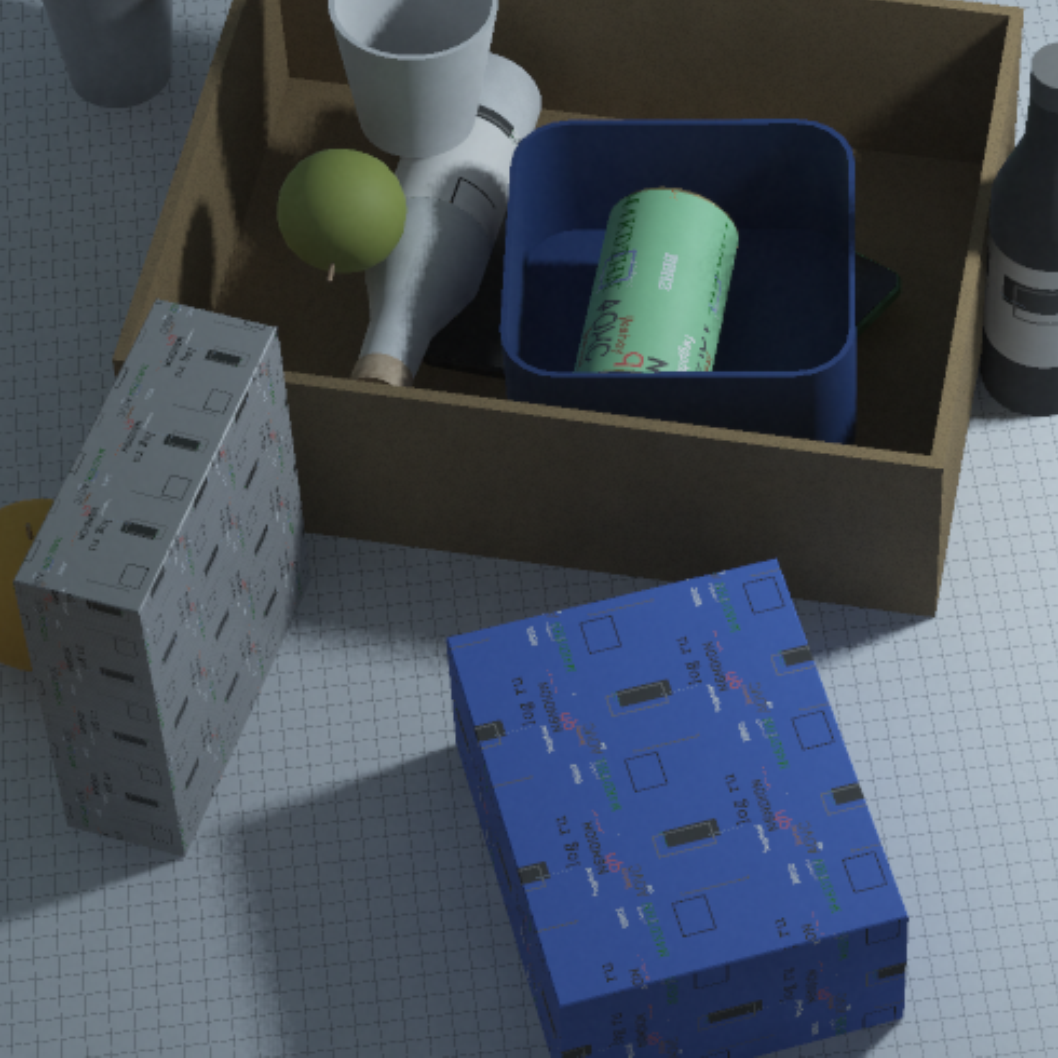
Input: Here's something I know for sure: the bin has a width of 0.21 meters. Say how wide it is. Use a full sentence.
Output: Edge to edge, the bin spans 0.21 meters.
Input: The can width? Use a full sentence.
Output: Edge to edge, the can spans 0.07 meters.
